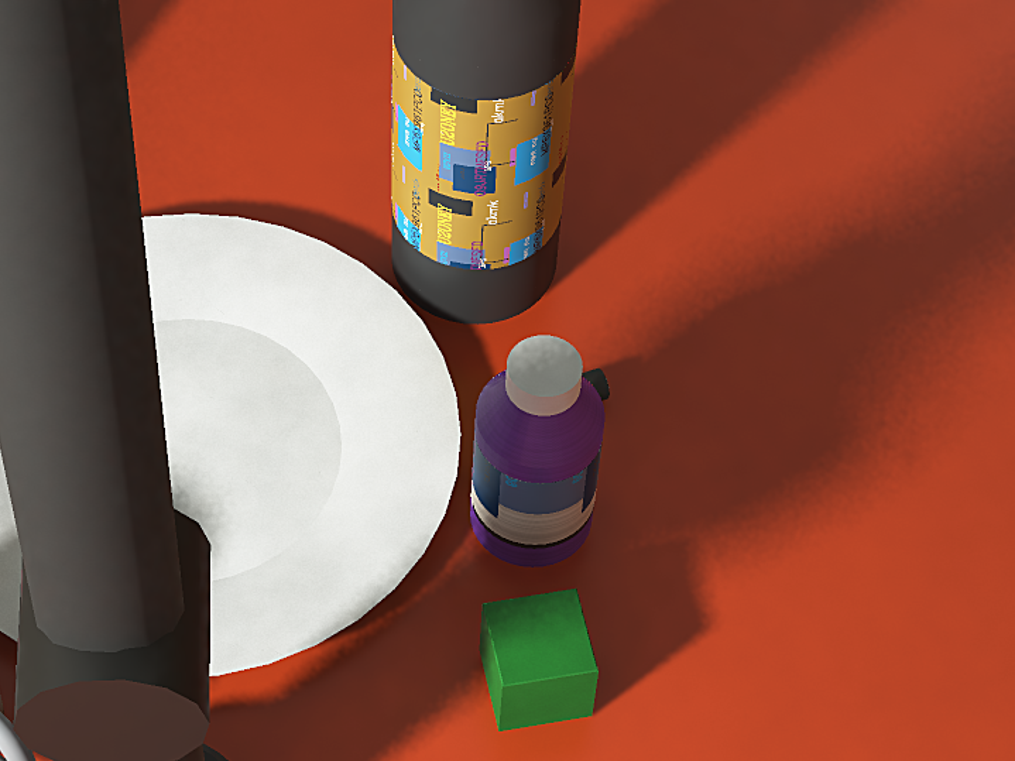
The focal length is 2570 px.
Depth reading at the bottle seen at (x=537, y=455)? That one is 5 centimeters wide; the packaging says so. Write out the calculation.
Physical span ≈ 5.0 cm, as given
Edges: (475, 445), (599, 456)
Apparent span = √((599 − 475)² + (456 − 445)²) = 124 px
Distance = focal length × physical span / apparent span = 2570 × 5.0 / 124 = 103.6 cm
